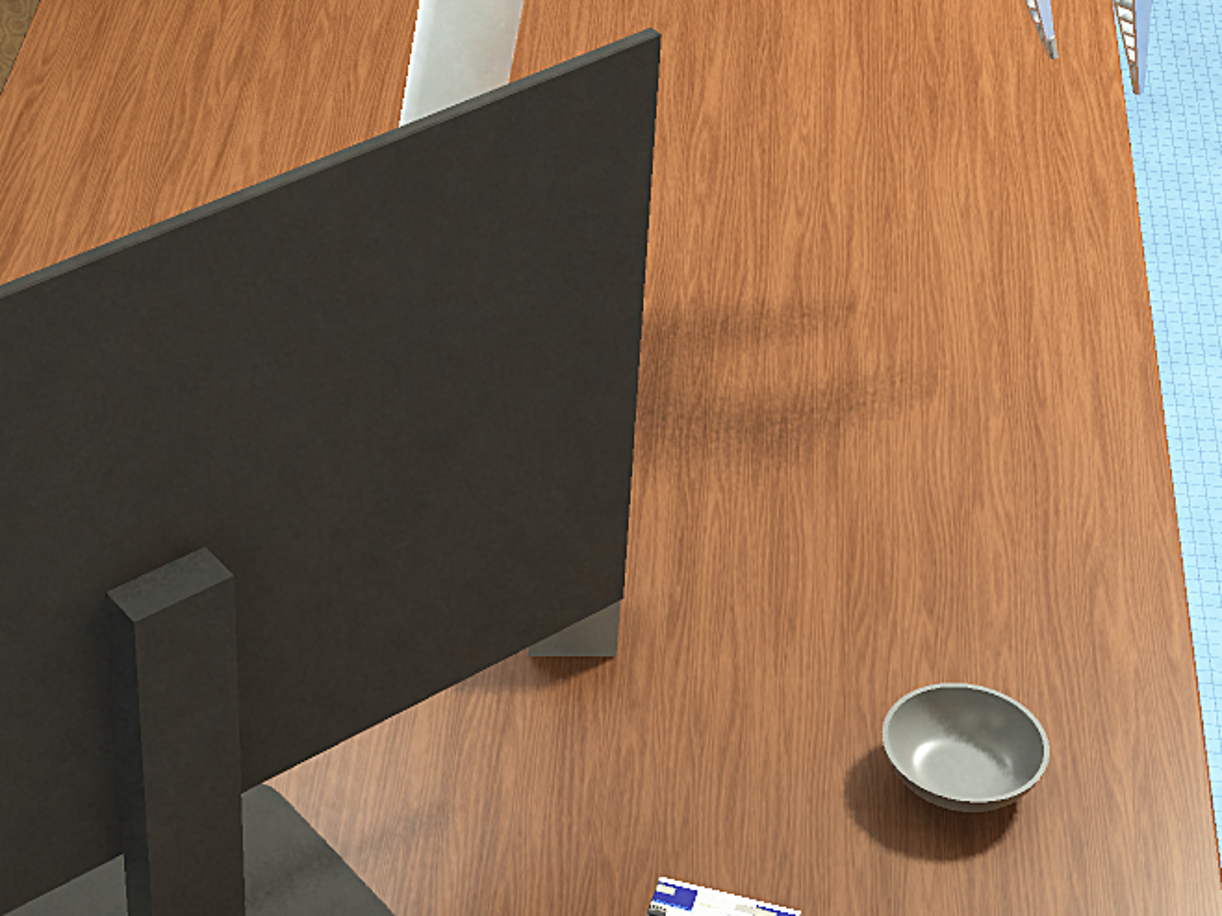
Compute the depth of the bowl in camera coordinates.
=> 173 centimetres
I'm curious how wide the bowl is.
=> 9 centimetres
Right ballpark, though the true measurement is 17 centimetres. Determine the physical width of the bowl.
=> 17 centimetres
